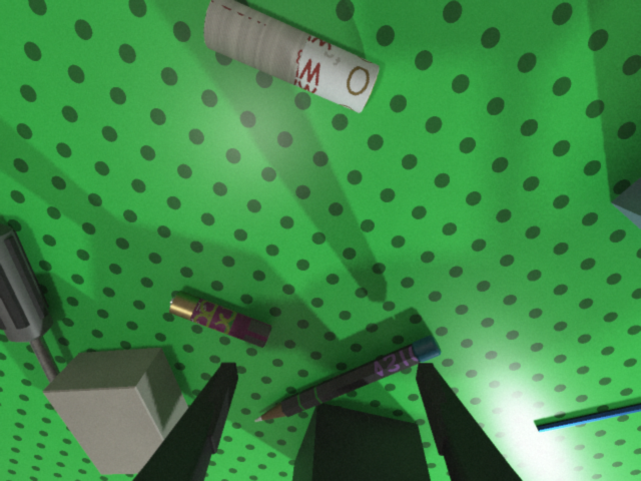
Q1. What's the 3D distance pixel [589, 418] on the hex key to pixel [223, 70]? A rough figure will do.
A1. 23 centimeters.

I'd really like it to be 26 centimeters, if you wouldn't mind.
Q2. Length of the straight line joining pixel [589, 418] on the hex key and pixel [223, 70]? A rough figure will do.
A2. 23 centimeters.

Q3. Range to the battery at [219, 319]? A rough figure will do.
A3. 14 centimeters.

